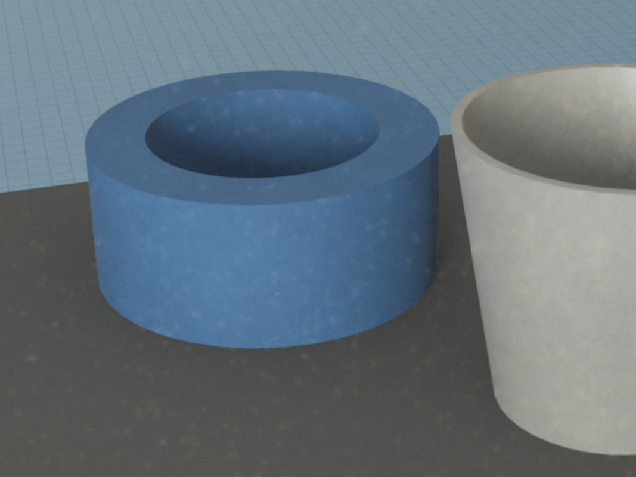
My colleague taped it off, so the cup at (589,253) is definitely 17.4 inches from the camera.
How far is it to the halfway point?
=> 8.7 inches
